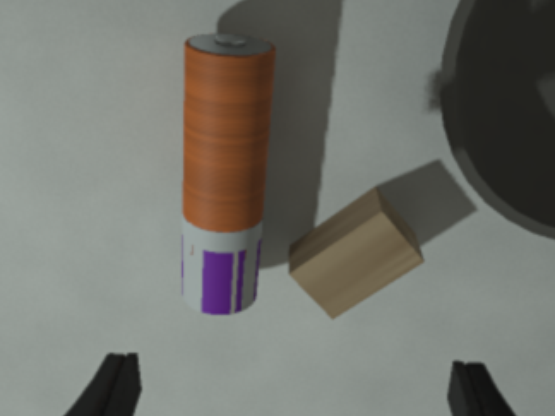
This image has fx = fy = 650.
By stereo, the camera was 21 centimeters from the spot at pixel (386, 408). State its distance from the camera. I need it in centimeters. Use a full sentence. The camera sees the spot at pixel (386, 408) at a depth of 21 cm.
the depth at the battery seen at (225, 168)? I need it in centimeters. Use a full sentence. The depth of the battery seen at (225, 168) is 14.9 cm.
